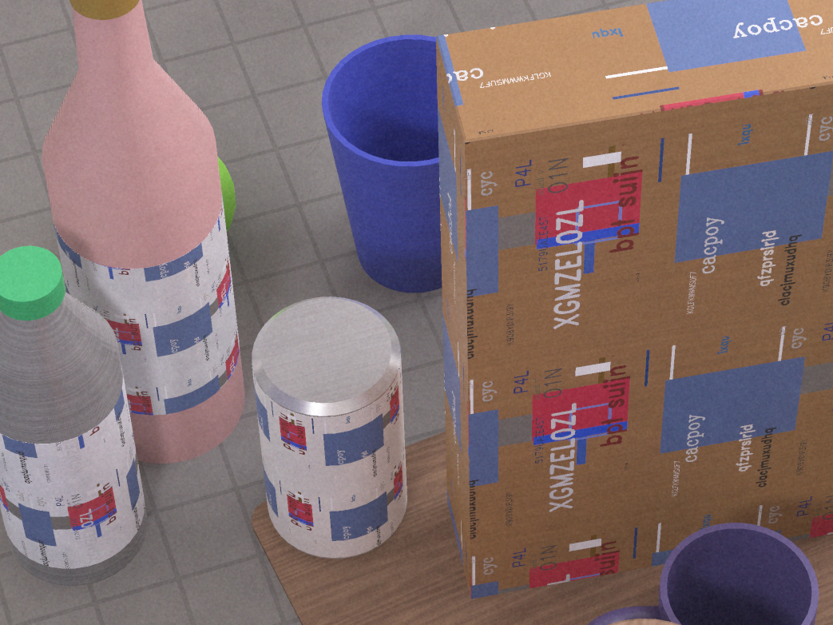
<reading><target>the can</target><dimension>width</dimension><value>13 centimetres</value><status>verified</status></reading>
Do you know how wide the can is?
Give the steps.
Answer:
Physical size ≈ 13.0 cm (your figure)
Answer: 13.0 cm
